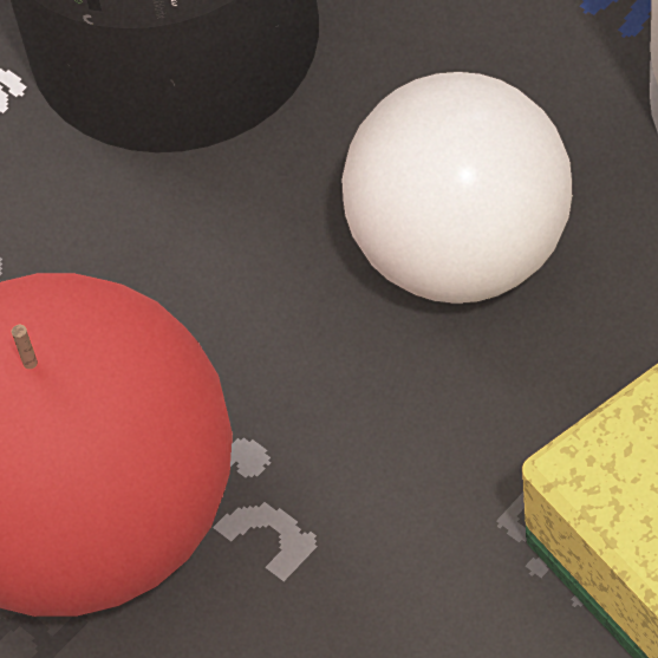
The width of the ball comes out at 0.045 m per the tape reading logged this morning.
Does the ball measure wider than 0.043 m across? yes
